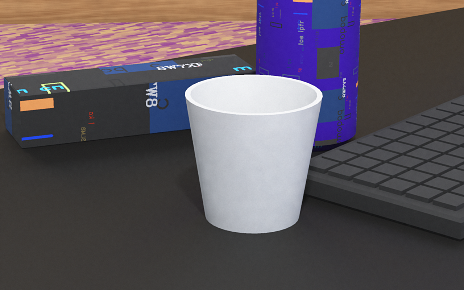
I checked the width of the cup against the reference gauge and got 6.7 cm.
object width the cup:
6.7 cm
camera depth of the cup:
83.2 cm
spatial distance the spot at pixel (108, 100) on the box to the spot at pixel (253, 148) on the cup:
20.2 cm
